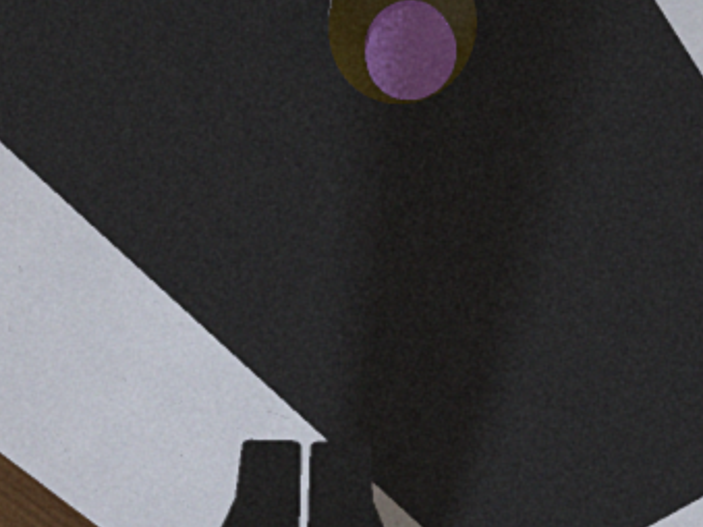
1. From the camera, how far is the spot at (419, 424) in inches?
20.7 in
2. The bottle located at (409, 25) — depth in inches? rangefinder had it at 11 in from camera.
11 in
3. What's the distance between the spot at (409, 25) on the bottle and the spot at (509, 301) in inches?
9.6 in
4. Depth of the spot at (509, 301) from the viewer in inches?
19.2 in
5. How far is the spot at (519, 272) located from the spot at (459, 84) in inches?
4.5 in
